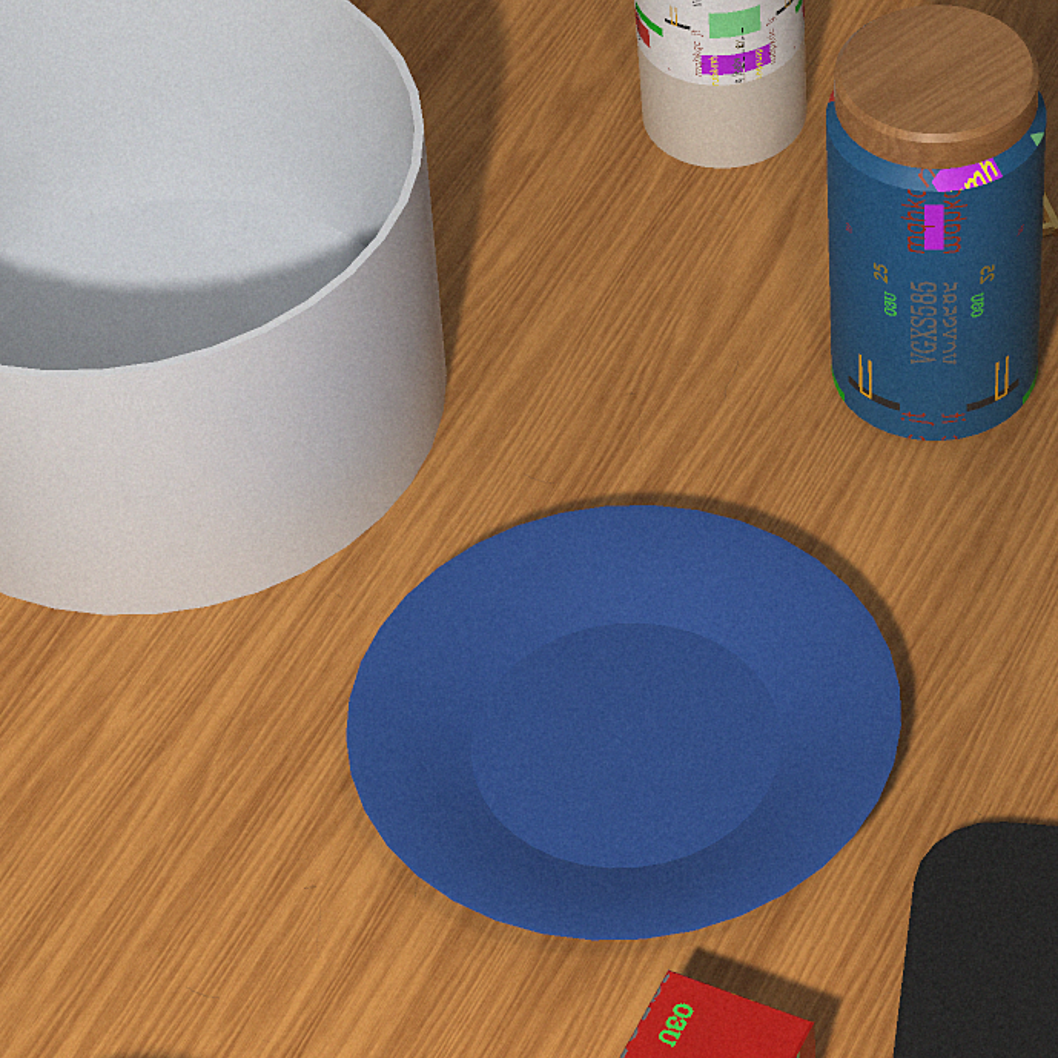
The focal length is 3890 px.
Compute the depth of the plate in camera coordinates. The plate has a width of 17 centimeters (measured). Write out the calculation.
Physical size: about 17.0 cm (your figure)
Endpoints: (347, 722), (900, 722)
Size in the image = 900 - 347 = 553 px
Distance = focal length * physical size / size in the image = 3890 * 17.0 / 553 = 119.6 cm
